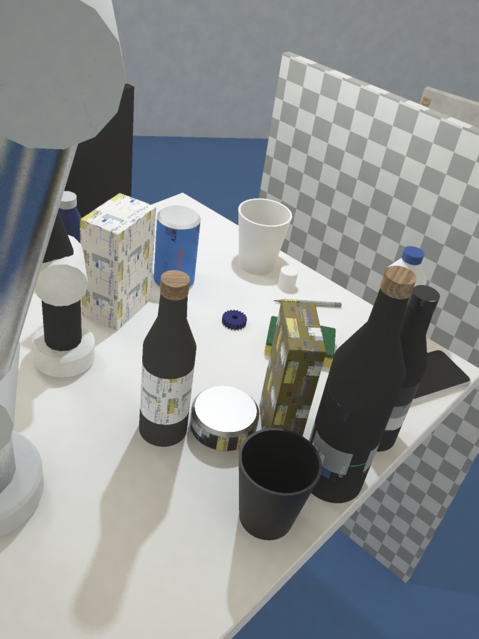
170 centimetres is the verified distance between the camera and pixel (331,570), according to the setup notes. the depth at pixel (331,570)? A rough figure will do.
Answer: 170 centimetres
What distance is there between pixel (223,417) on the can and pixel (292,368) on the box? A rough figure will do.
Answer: Approximately 13 centimetres
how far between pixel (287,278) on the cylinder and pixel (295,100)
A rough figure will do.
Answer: Approximately 47 centimetres
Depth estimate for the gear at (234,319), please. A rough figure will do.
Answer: Approximately 98 centimetres
